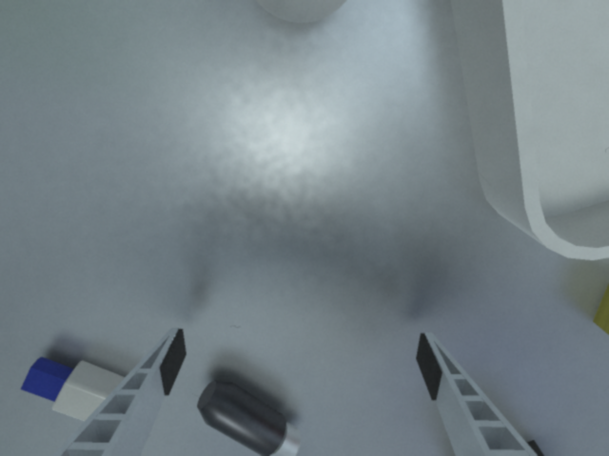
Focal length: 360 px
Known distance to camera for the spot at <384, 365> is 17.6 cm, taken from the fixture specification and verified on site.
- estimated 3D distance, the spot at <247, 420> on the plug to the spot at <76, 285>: 9.5 cm.
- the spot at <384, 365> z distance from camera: 17.6 cm.
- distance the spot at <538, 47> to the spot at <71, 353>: 22.4 cm.
